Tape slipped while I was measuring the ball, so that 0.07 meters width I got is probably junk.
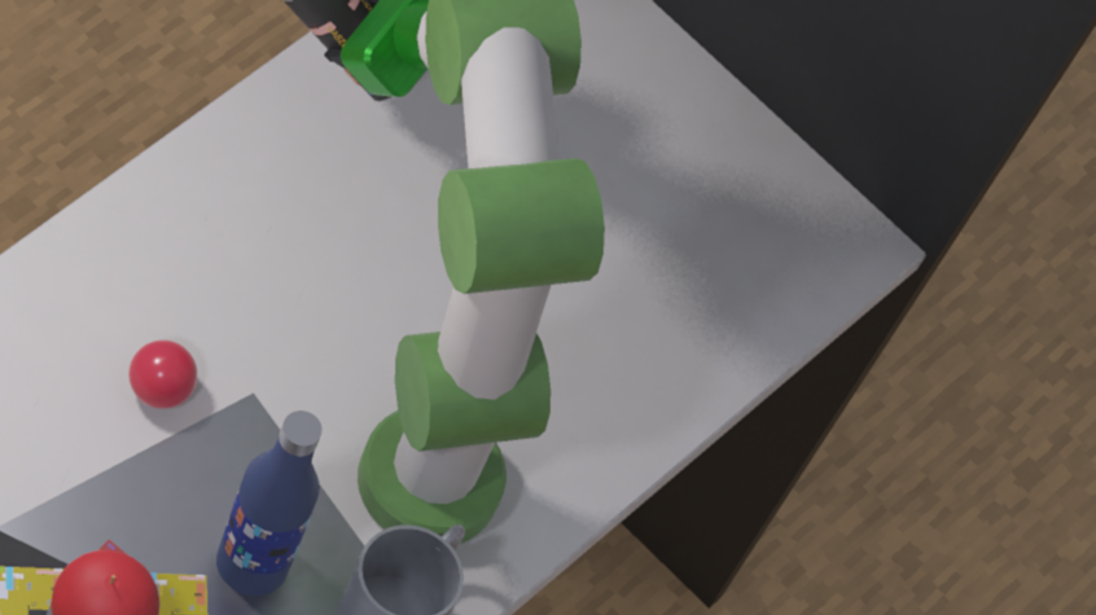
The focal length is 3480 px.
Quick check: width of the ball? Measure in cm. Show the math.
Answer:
Distance from the camera ≈ 282.2 cm
Edges: (139, 350), (187, 398)
Span in pixels = √((187 - 139)² + (398 - 350)²) = 68 px
True span = distance from the camera × span in pixels / focal length = 282.2 × 68 / 3480 = 5.5 cm
